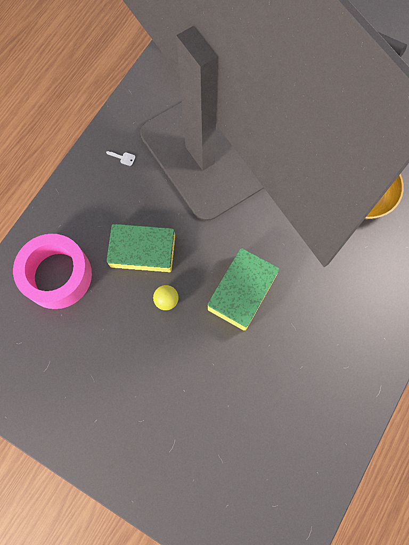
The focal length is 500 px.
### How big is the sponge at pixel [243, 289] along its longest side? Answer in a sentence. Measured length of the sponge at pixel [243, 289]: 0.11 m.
It's 0.11 m long.

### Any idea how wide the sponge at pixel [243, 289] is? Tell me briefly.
0.07 m wide.

